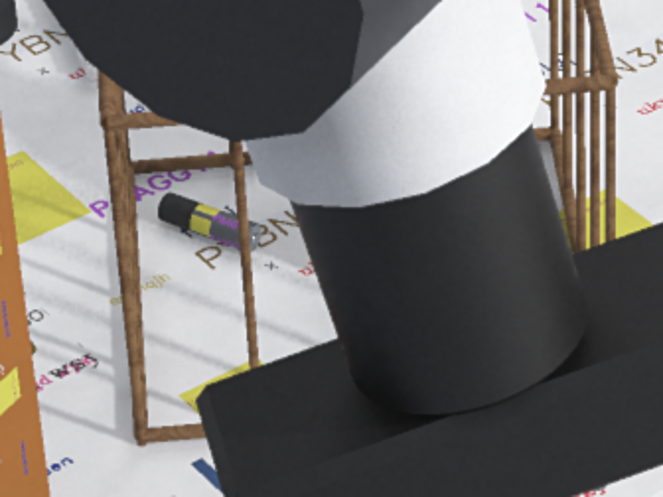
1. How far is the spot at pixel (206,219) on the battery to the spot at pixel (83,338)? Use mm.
about 89 mm
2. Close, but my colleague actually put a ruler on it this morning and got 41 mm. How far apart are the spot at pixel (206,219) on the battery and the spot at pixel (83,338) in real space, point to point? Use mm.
41 mm
